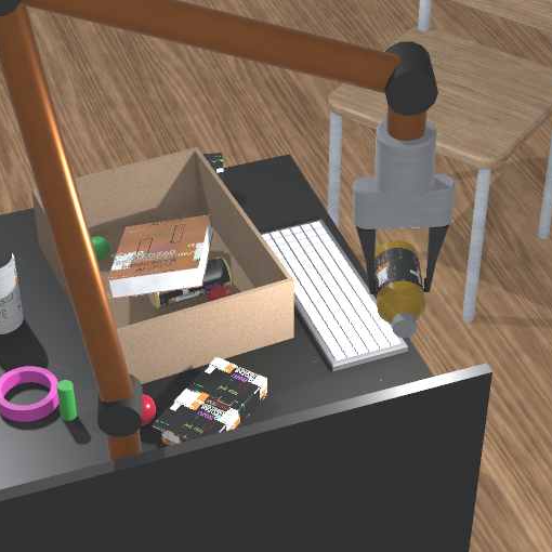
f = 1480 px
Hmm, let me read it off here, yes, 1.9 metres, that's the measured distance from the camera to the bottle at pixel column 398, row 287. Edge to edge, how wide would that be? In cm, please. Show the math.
Distance ≈ 190.0 cm, as given
Edge pixels: (375, 292), (423, 285)
Span in the image = √((423 − 375)² + (292 − 285)²) = 49 px
Real span = distance × span in the image / focal length = 190.0 × 49 / 1480 = 6.3 cm
